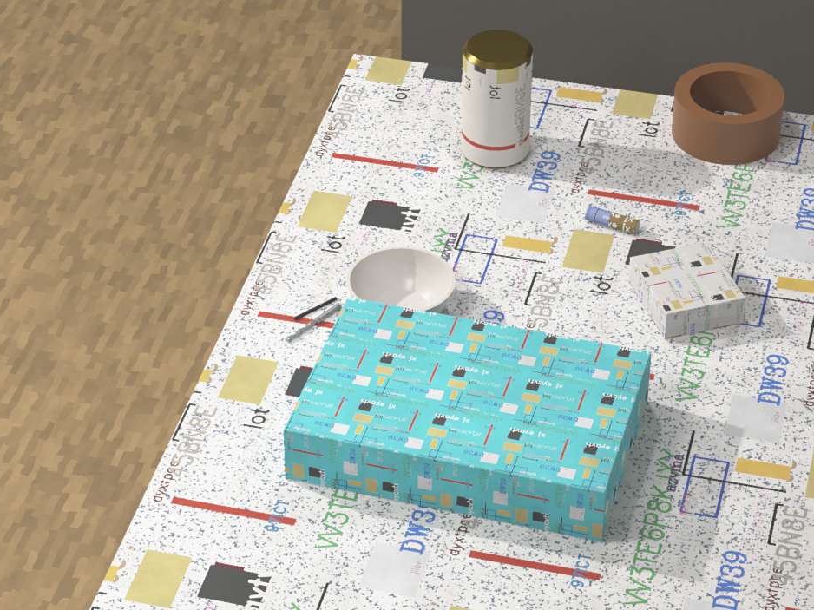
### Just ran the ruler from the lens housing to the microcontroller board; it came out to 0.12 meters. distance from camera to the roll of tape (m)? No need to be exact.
2.5 meters

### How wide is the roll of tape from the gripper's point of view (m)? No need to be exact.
0.1 meters

